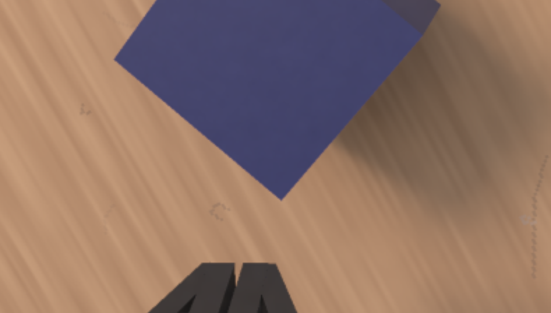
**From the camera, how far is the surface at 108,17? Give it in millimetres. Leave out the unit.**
145

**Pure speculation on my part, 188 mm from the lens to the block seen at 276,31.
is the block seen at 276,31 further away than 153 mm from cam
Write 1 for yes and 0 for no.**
0

